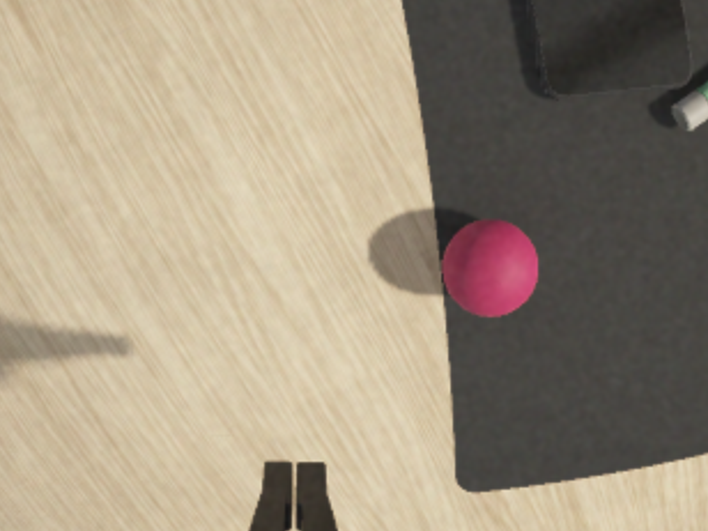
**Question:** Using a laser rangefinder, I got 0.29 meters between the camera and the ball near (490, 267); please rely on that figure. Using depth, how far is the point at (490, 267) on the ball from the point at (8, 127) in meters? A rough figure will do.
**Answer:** 0.33 meters.

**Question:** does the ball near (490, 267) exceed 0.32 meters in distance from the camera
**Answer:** No.

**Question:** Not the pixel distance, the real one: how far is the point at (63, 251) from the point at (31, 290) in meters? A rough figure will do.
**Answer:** 0.05 meters.

